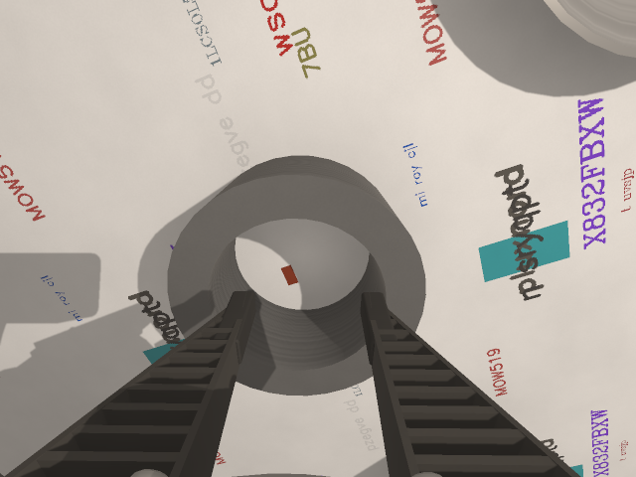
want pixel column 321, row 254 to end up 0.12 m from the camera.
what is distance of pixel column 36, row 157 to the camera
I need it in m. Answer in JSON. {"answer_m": 0.159}
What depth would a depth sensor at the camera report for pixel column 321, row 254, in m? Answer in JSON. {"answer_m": 0.18}
